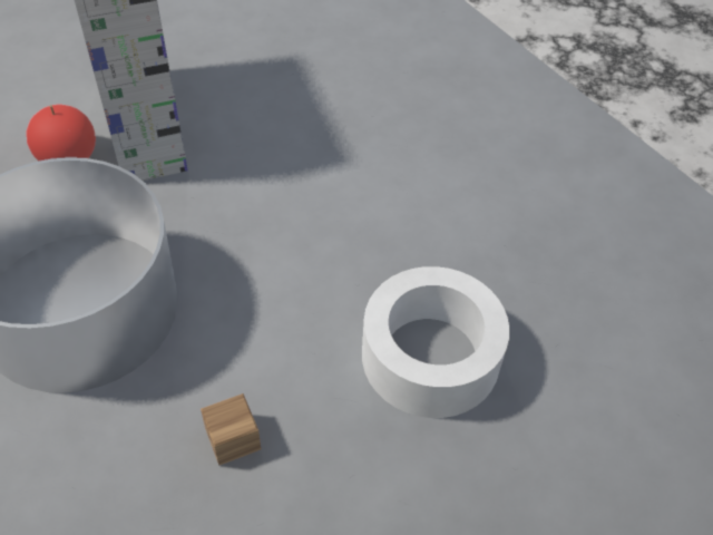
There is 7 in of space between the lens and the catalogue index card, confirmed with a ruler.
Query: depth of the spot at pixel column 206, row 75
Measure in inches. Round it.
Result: ~36 in
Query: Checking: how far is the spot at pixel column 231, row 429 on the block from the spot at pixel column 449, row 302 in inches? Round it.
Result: ~8 in
